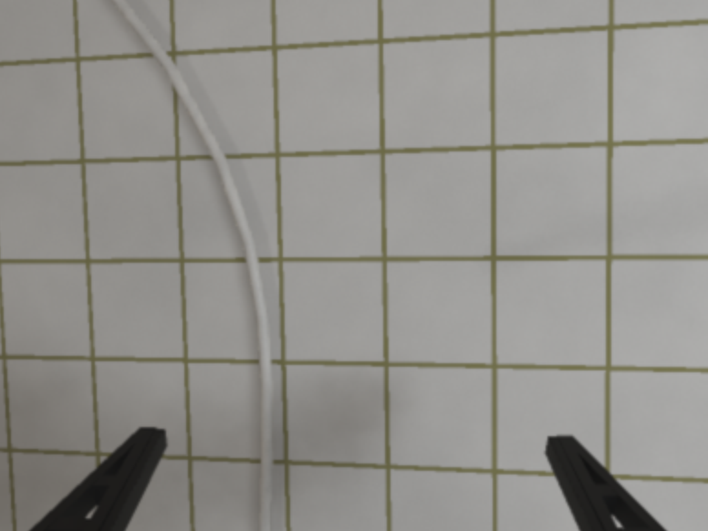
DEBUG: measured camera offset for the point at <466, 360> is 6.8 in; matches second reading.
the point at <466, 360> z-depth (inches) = 6.8
